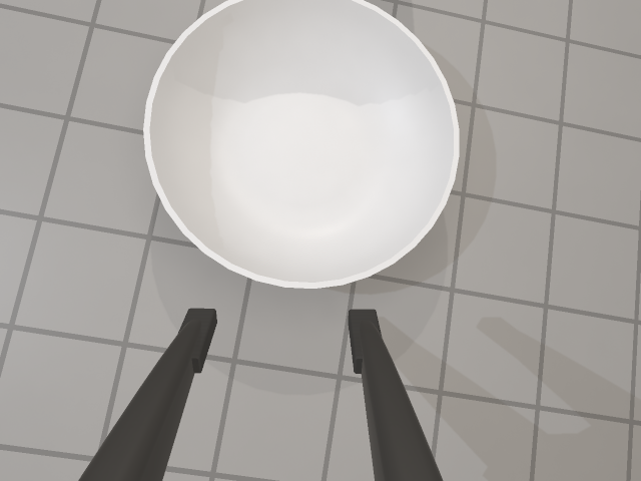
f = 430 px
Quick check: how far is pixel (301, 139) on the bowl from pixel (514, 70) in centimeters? Around 14.6 centimetres
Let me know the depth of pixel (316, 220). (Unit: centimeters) Around 24.5 centimetres
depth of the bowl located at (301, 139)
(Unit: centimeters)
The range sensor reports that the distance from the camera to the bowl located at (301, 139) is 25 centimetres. 25 centimetres
